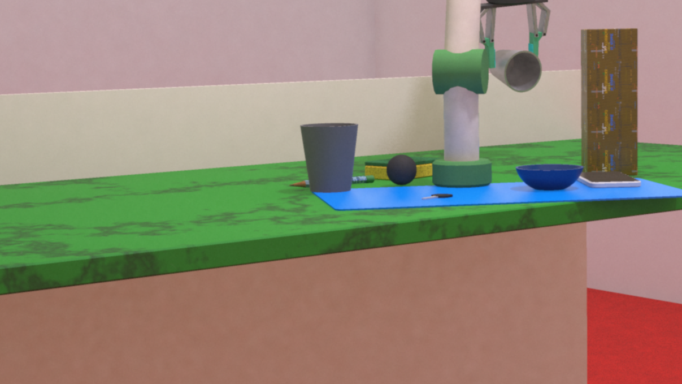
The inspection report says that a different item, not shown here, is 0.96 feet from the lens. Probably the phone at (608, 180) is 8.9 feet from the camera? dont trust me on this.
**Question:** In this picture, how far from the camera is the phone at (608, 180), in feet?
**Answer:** around 6.5 feet

